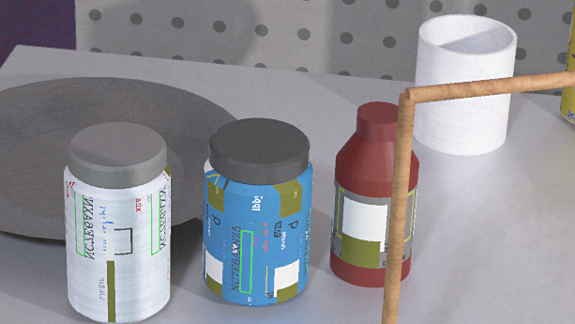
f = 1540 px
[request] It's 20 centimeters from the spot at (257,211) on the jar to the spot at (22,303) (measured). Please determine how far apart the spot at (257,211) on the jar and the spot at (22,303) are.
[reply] I'll go with the given 20 centimeters.
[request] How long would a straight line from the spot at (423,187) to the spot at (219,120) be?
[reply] Straight line: 19.8 centimeters.
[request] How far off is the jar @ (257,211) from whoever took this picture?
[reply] The depth is 114.1 centimeters.
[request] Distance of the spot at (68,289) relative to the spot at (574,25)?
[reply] I get 55.1 centimeters.
